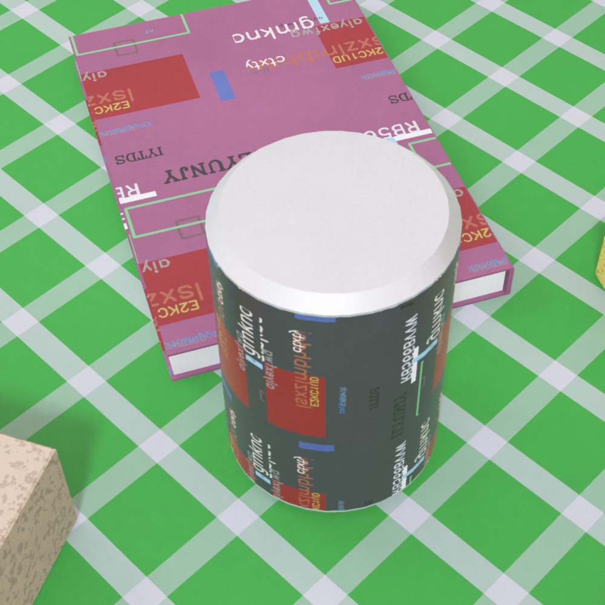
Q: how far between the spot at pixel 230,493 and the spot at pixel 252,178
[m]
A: 0.117
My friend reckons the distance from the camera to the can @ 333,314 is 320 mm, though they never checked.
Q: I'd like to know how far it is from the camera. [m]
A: 0.316
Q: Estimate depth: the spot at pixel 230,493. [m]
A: 0.403
